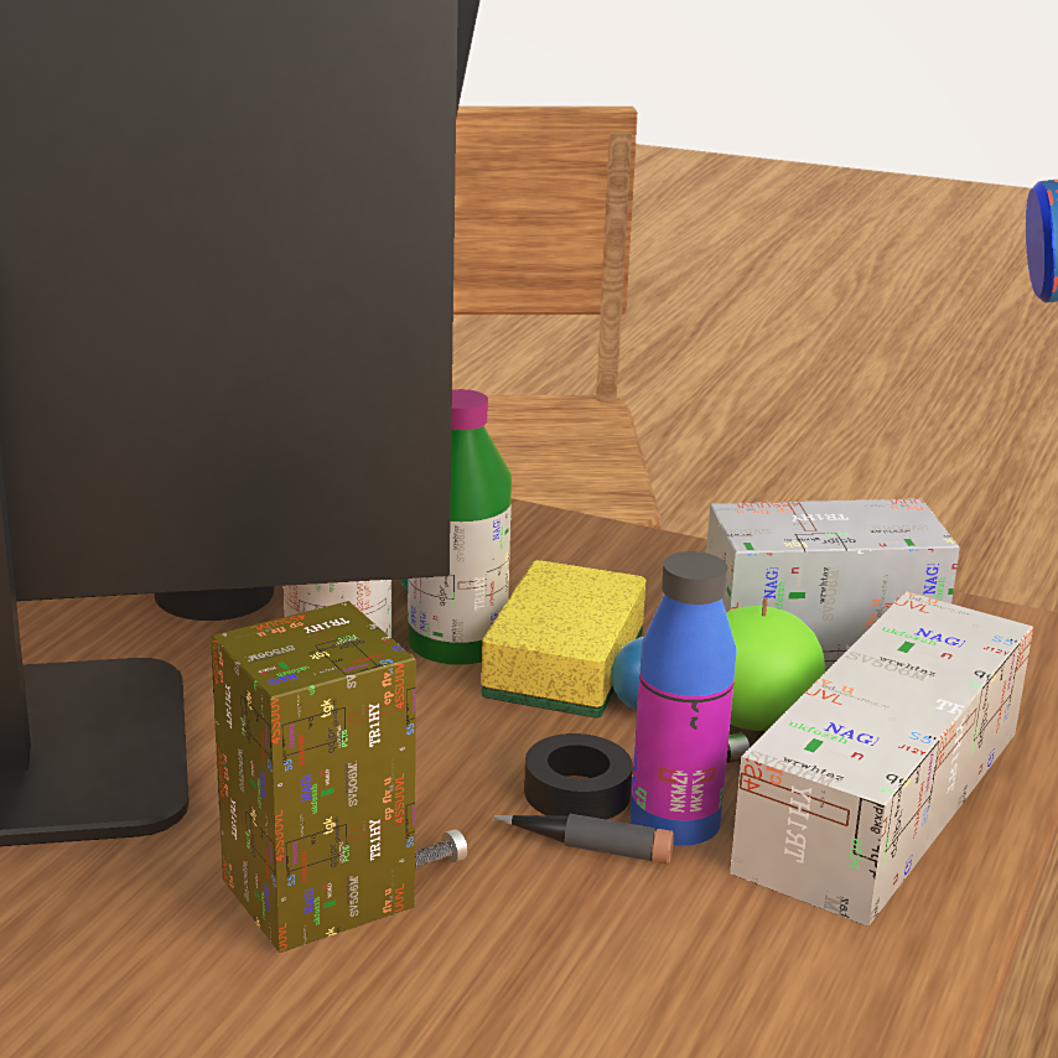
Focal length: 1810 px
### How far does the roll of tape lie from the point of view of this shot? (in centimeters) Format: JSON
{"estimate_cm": 95}

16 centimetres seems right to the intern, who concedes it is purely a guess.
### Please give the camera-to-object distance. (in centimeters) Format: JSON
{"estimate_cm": 95}

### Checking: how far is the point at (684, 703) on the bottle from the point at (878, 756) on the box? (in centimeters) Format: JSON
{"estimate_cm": 9}

